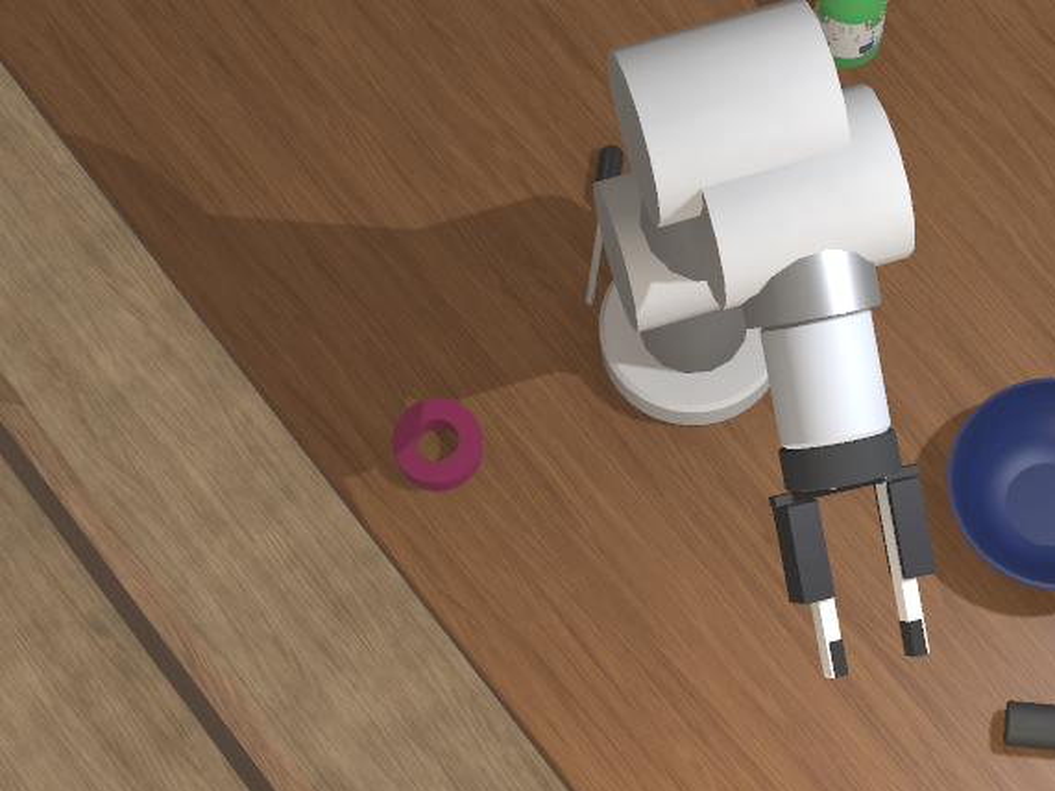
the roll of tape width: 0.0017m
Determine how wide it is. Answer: 0.0017m can't be right. It looks like about 0.06m.
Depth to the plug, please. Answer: 1.88m
